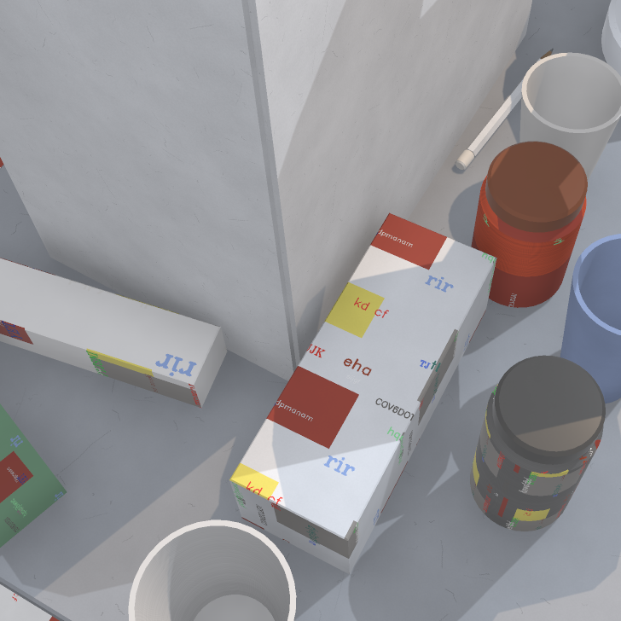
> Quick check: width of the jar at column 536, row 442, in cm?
Roughly 5.6 centimetres.
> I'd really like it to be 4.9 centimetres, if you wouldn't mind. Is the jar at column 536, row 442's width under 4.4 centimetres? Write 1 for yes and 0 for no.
0
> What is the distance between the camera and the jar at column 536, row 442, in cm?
Roughly 51.2 centimetres.
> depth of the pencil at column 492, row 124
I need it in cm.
Roughly 75.7 centimetres.
